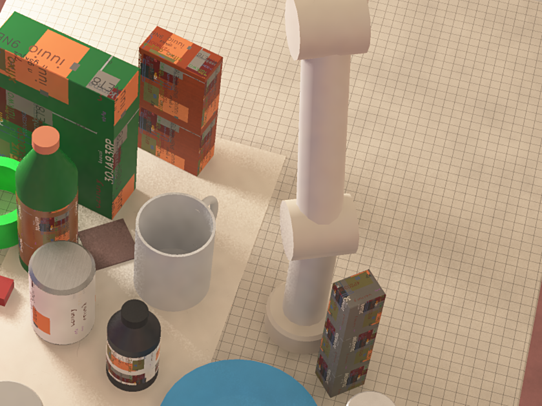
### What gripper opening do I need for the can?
0.07 m

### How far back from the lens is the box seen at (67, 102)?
1.99 m

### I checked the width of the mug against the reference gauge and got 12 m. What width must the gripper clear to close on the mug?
It looks closer to 0.09 m, so I'd double-check that 12 m.

